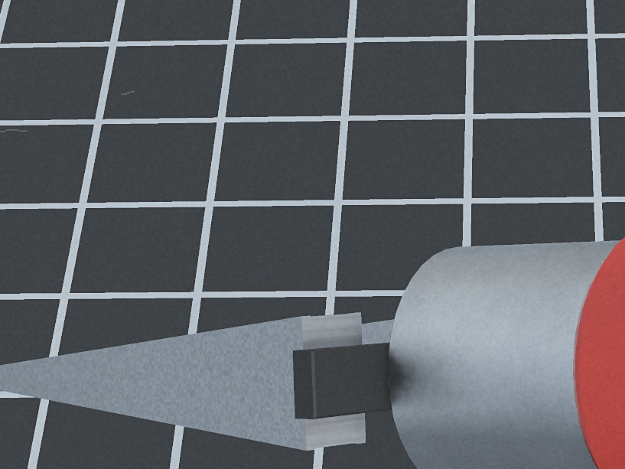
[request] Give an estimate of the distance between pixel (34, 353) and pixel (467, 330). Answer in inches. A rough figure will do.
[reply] 17 in.
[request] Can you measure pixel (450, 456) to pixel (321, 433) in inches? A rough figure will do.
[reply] 1 in.
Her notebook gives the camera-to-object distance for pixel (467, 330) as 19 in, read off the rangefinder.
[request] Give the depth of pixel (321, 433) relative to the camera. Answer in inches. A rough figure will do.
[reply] 19 in.
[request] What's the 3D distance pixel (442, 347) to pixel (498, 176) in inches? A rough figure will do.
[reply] 17 in.
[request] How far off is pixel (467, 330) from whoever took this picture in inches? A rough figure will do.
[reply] 19 in.
